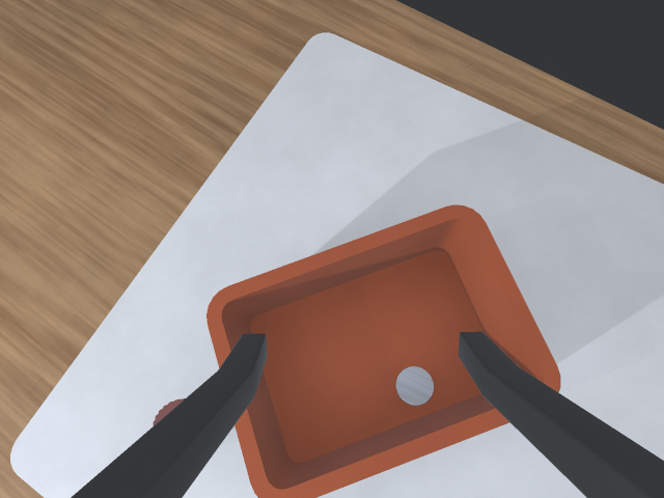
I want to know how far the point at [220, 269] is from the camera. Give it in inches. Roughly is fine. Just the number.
11
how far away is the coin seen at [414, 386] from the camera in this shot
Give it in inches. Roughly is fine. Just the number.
9
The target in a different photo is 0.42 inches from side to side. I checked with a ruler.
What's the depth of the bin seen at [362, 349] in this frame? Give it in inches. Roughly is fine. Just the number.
10
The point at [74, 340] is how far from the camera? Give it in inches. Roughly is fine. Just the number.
10
